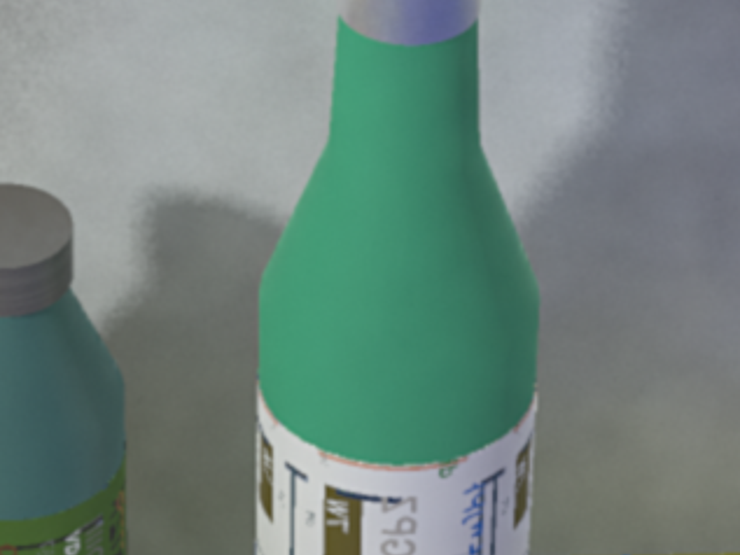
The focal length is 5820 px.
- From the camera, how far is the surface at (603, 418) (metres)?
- Close to 1.36 meters.
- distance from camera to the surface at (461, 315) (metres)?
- Its depth is about 1.22 meters.
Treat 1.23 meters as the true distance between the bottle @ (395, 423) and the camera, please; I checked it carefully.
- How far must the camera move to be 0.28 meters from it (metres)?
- Going by the figure you gave, it's 0.95 meters.
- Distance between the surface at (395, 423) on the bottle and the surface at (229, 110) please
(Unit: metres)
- It comes to 0.11 meters.
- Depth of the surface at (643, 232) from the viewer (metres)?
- 1.33 meters.
